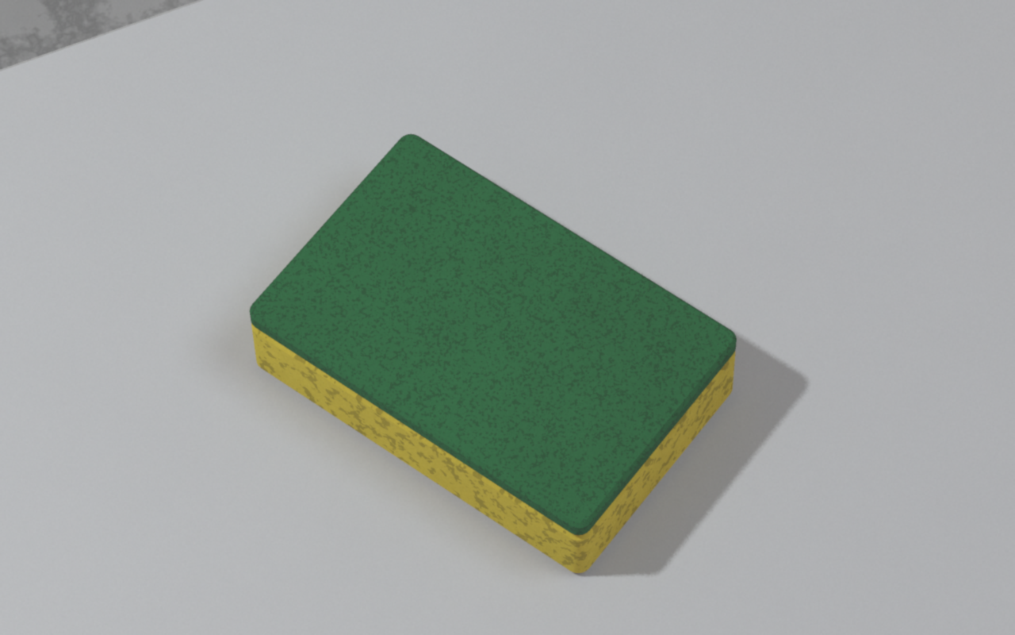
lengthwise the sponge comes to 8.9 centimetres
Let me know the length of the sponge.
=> Based on your figure, 8.9 centimetres.
